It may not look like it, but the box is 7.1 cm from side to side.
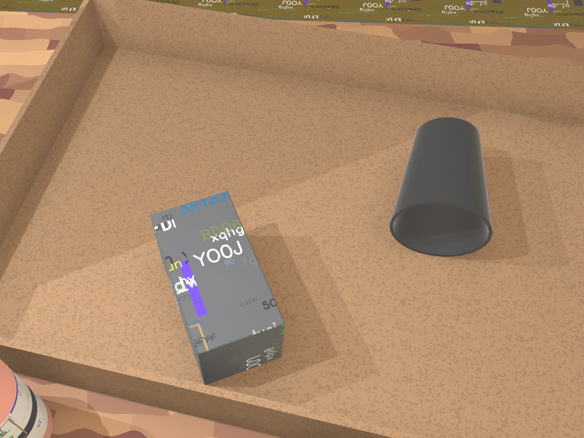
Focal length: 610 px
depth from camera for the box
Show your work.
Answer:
Real span = 7.1 cm (given)
Opposite edges: (175, 300), (262, 271)
Span in the image = sqrt((262 - 175)^2 + (300 - 271)^2) = 92 px
Depth = focal length * real span / span in the image = 610 * 7.1 / 92 = 47.1 cm
